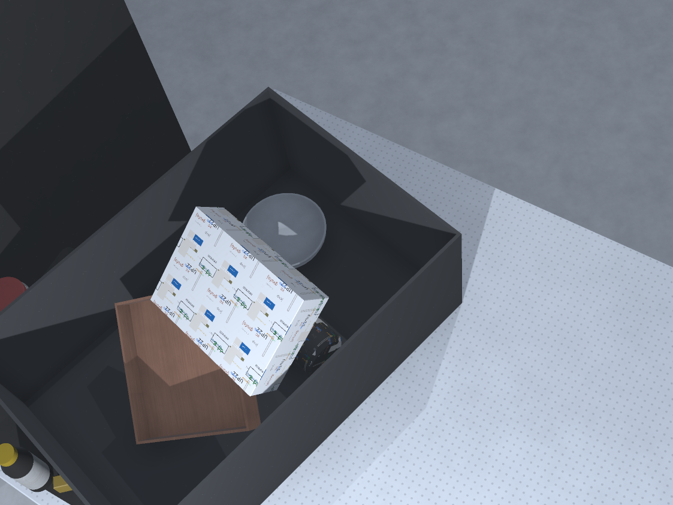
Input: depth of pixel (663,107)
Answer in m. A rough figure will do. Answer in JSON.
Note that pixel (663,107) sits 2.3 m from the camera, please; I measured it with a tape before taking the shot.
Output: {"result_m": 2.3}
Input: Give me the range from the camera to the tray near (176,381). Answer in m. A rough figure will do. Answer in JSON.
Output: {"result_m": 1.3}
